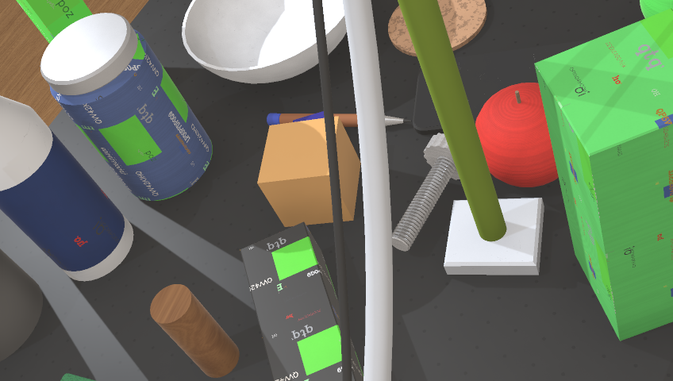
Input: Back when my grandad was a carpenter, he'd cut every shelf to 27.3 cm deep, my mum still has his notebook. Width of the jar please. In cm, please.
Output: 7.8
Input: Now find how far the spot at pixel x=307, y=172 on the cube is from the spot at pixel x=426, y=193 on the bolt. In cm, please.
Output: 8.6
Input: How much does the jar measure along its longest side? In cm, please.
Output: 15.7
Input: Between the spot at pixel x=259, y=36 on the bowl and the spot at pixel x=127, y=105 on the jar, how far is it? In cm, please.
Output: 20.7
